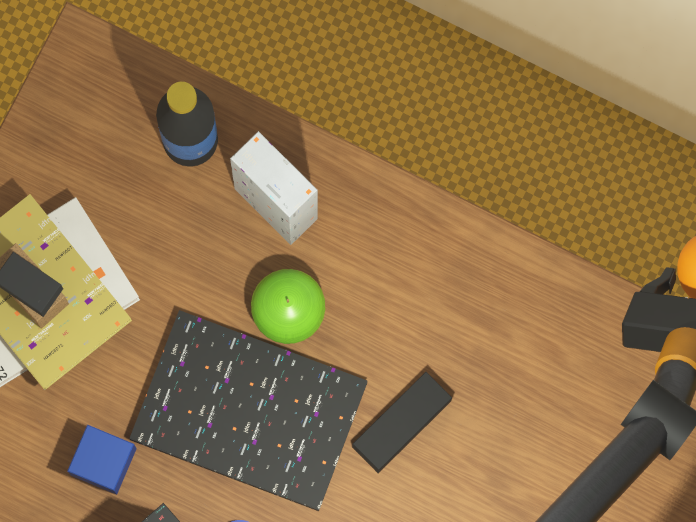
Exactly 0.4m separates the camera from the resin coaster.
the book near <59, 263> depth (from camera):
3.5m
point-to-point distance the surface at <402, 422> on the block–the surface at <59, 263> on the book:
0.4m
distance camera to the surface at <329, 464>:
3.5m
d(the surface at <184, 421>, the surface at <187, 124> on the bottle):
0.3m
